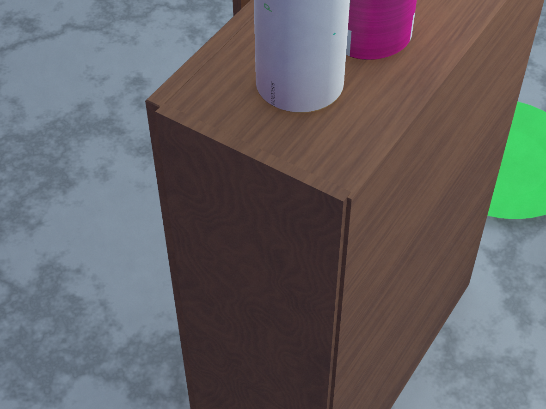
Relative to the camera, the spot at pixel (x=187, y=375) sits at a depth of 1028 mm.
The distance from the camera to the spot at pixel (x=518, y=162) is 1416 mm.
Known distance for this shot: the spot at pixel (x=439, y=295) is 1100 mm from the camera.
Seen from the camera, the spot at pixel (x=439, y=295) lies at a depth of 1100 mm.
